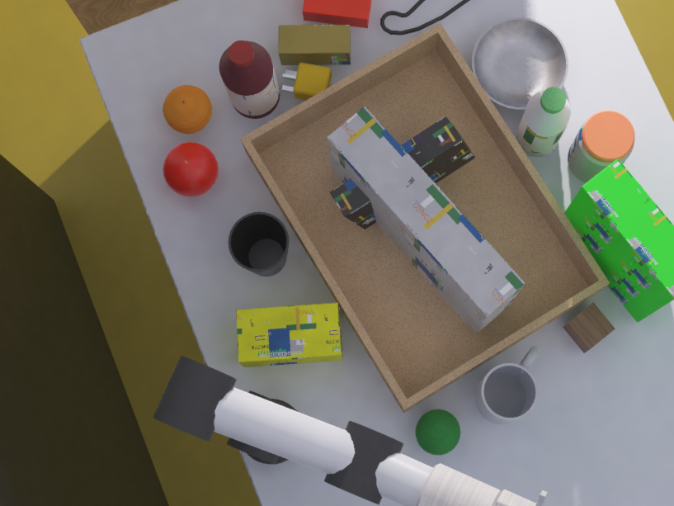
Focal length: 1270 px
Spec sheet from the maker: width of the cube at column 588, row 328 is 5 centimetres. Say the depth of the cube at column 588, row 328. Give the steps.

Actual size ≈ 5.0 cm (as stated)
Edge pixels: (573, 340), (604, 315)
Apparent size = √((604 − 573)² + (340 − 315)²) = 40 px
Distance from the camera = focal length × actual size ÷ apparent size = 1270 × 5.0 ÷ 40 = 158.8 cm
